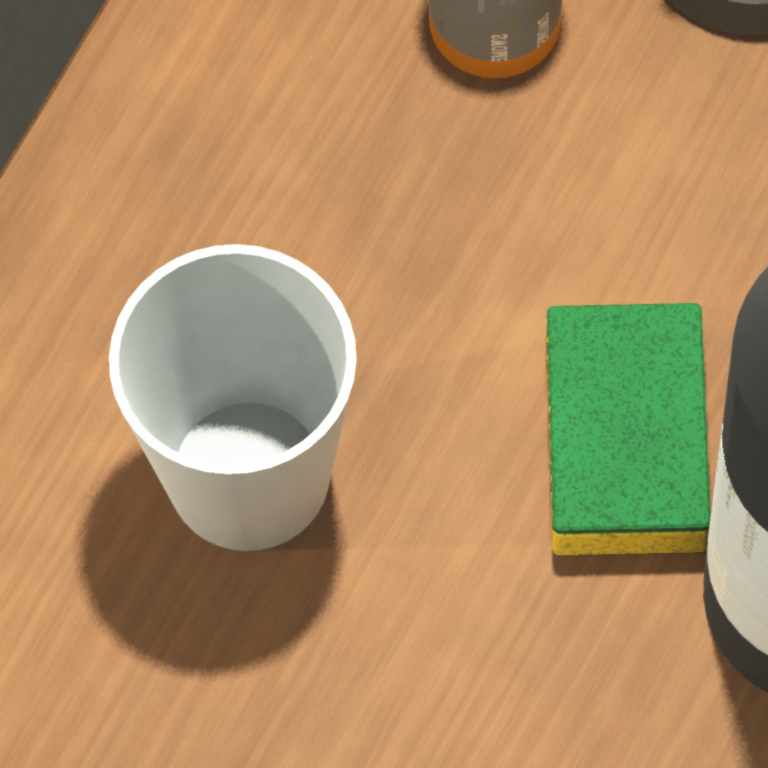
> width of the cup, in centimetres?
Approximately 8 centimeters.
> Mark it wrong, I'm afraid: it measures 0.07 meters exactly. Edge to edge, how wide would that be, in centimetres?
It's 7 centimeters.
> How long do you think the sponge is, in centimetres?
It's 8 centimeters long.
